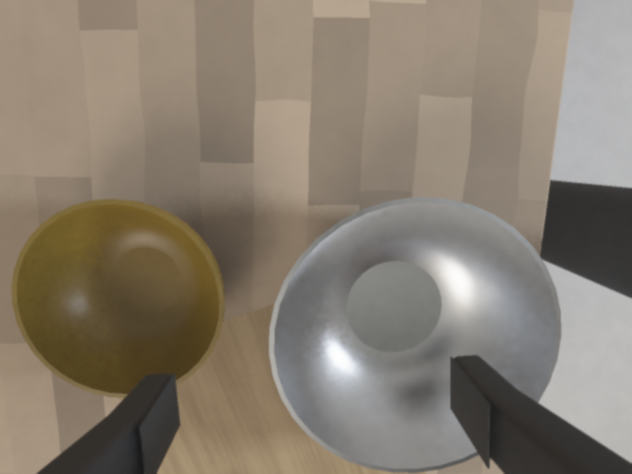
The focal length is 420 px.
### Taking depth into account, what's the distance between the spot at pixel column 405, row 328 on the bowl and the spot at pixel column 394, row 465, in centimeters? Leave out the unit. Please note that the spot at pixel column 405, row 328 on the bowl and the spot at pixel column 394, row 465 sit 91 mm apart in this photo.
9.1

